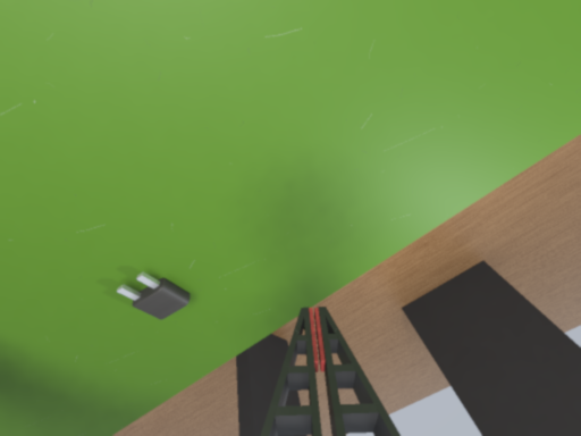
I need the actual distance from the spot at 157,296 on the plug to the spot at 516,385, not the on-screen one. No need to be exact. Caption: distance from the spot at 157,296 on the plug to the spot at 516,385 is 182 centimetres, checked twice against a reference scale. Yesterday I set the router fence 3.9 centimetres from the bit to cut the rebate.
182 centimetres
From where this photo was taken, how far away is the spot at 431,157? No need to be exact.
Around 21 centimetres
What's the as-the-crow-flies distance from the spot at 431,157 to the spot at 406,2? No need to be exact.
Around 11 centimetres
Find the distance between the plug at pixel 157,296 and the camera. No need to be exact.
Around 22 centimetres
